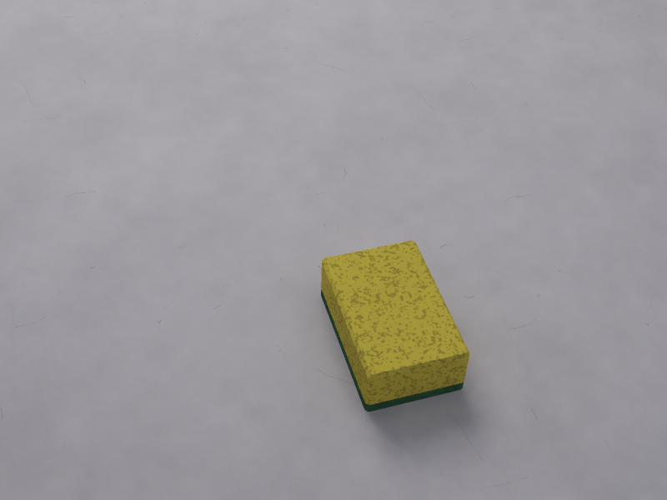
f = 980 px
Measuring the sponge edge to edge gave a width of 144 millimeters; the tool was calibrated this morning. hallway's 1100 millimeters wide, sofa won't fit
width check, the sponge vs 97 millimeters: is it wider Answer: Yes.
